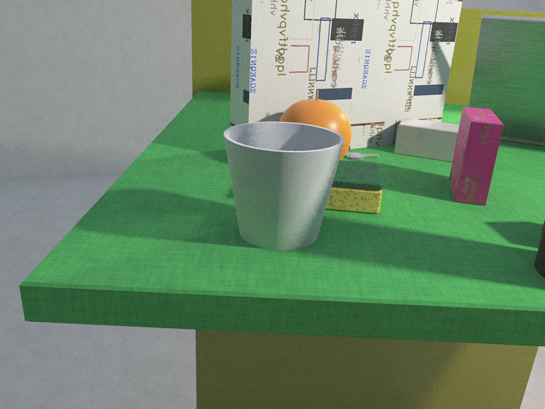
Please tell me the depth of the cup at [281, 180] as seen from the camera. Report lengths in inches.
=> 13.3 inches.
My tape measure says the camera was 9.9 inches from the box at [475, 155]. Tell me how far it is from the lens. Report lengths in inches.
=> 9.9 inches.
